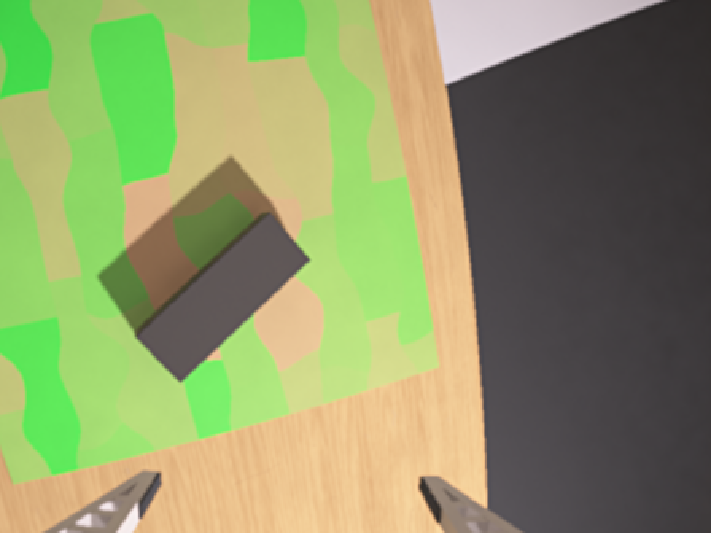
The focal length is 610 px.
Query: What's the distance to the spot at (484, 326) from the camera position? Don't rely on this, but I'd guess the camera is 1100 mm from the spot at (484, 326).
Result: 1040 mm.
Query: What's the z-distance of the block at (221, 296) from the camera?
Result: Looks like 403 mm.
